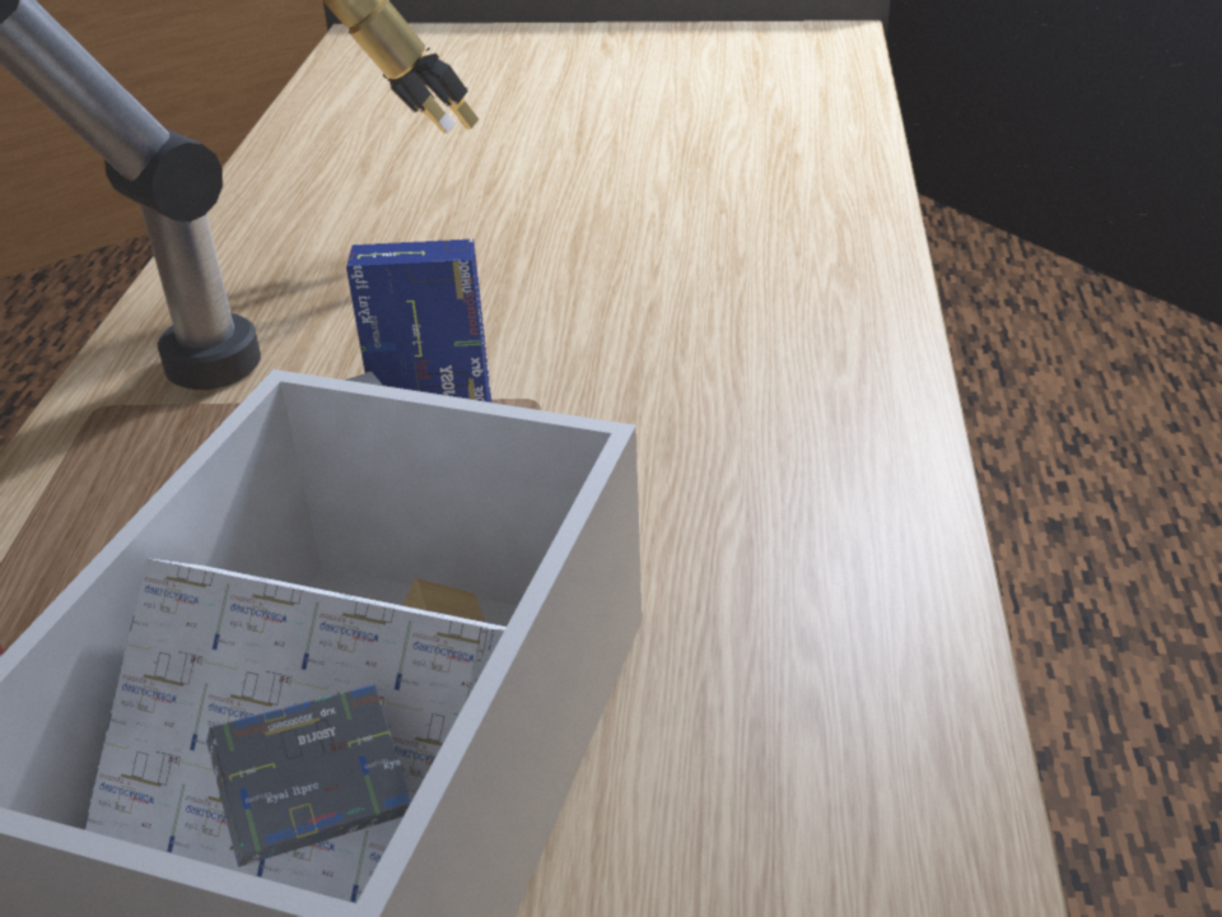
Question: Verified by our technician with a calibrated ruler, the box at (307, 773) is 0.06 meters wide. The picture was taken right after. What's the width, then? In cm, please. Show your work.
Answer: Actual span ≈ 6.0 cm (from the question)
No estimate is needed, so the answer is 6.0 cm.
